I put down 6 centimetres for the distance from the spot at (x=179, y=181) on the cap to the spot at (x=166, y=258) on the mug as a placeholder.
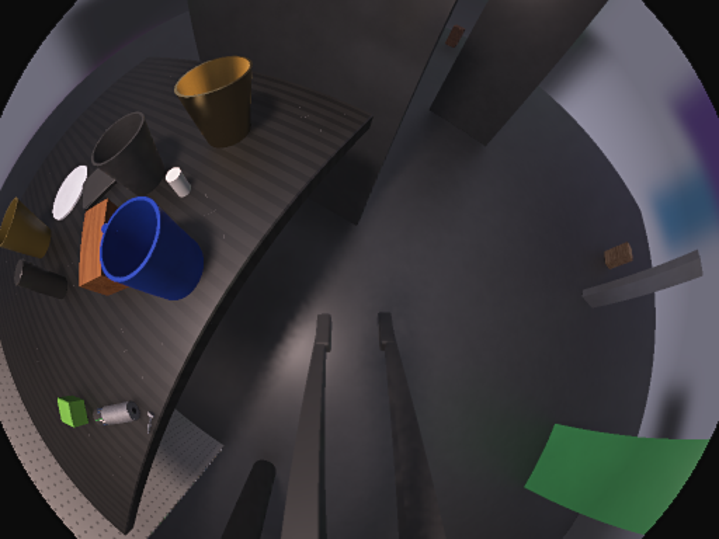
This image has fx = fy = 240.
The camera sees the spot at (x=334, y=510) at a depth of 63 centimetres.
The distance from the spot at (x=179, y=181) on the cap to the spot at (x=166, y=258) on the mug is 11 centimetres.
